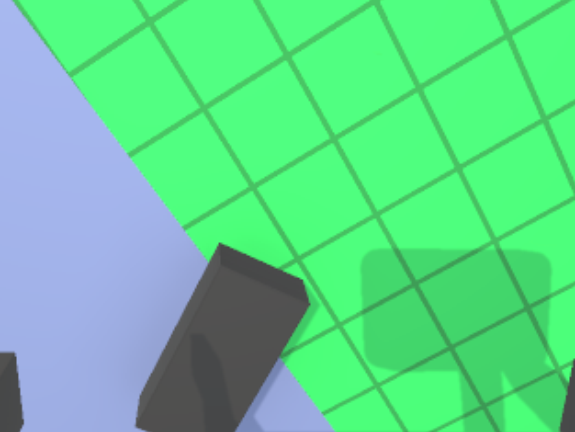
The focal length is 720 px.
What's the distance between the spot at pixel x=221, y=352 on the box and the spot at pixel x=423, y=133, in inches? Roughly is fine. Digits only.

4

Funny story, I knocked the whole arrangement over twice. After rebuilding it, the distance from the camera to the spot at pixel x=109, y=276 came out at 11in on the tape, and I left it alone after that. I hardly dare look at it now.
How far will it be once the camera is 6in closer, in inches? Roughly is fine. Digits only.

5

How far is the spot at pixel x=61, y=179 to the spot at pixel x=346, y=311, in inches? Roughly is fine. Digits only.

5

